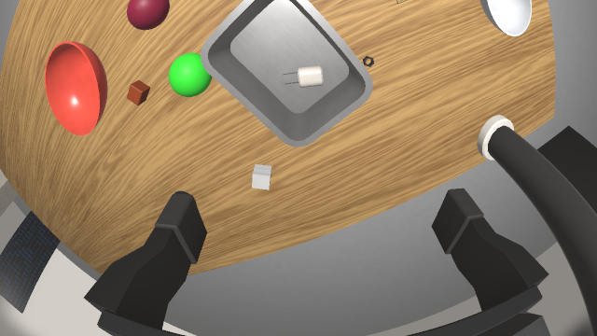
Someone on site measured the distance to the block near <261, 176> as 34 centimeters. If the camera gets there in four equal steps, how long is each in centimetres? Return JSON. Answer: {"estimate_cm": 8.5}
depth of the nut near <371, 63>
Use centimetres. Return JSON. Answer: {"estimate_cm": 26.2}
